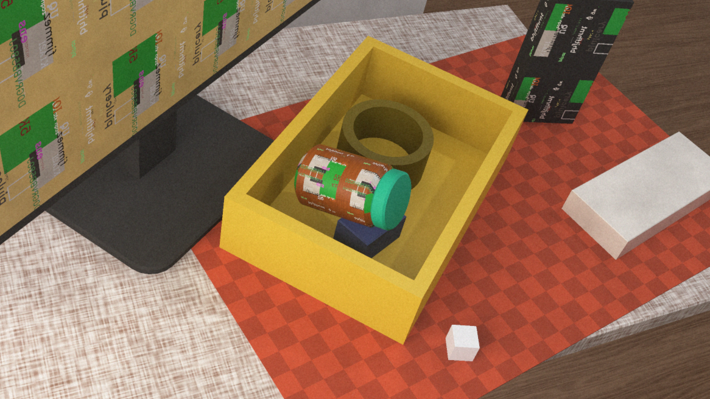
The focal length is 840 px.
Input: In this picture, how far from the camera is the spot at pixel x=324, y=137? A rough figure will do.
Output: Relative to the camera, the spot at pixel x=324, y=137 sits at a depth of 93 centimetres.
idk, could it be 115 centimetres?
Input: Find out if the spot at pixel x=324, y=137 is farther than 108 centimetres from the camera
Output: No
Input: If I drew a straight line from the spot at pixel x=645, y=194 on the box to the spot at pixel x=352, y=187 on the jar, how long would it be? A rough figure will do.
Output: The Euclidean distance from the spot at pixel x=645, y=194 on the box to the spot at pixel x=352, y=187 on the jar measures 36 centimetres.
